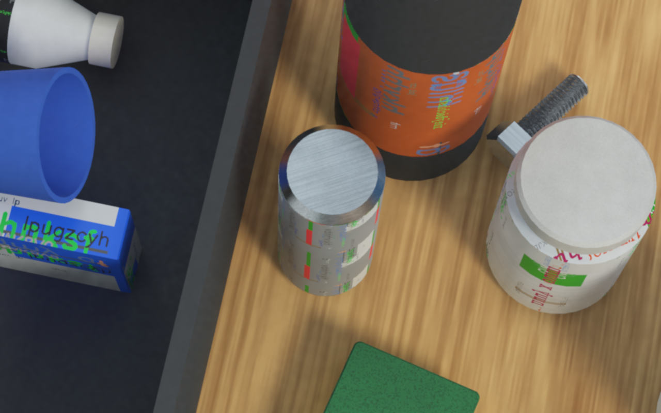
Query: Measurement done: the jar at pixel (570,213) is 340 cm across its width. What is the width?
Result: That 340 cm doesn't fit this picture. I'd estimate 7.4 cm.
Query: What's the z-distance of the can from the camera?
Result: around 90.5 cm
